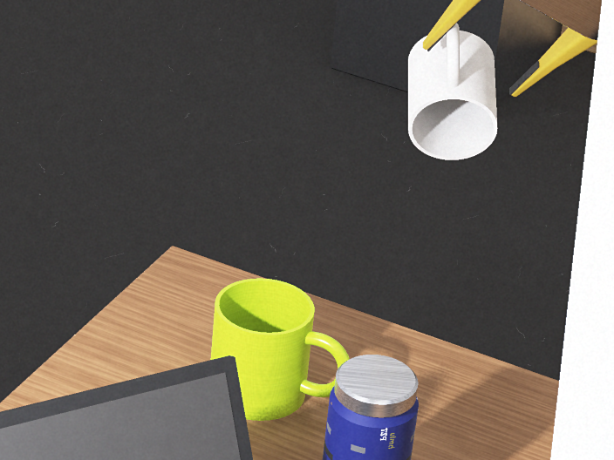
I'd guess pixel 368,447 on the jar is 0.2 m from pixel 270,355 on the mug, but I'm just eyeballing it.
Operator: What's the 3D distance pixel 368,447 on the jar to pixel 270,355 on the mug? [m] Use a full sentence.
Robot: The 3D distance between pixel 368,447 on the jar and pixel 270,355 on the mug comes to 0.15 m.
